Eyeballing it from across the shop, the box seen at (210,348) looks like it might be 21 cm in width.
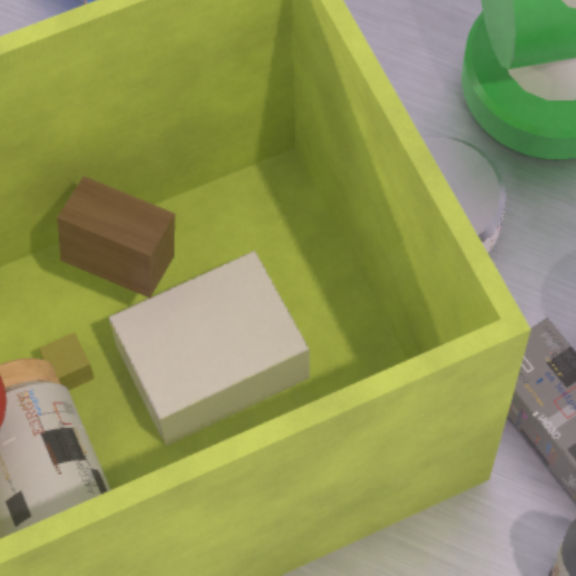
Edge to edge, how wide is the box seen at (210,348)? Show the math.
Depth ≈ 97.7 cm
Edge pixels: (135, 382), (286, 310)
Size in pixels = √((286 - 135)² + (382 - 310)²) = 167 px
Focal length ≈ 1700 px
Real size = depth × size in pixels / focal length = 97.7 × 167 / 1700 = 9.6 cm
